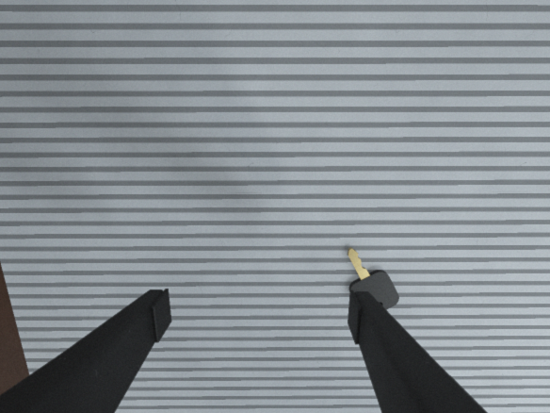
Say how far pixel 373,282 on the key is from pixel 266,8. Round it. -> Approximately 17 centimetres.
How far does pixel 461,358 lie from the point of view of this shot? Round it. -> Approximately 19 centimetres.
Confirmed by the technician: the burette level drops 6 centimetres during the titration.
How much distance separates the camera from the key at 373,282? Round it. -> Approximately 17 centimetres.
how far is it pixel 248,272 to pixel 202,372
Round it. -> Approximately 8 centimetres.
